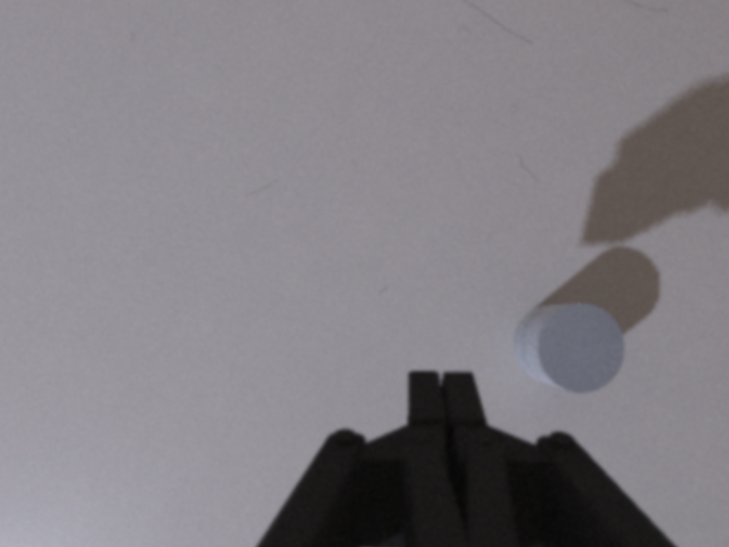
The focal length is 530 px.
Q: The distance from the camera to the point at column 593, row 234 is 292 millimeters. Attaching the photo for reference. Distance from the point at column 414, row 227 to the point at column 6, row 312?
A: 217 millimeters
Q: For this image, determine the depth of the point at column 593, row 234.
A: 292 millimeters
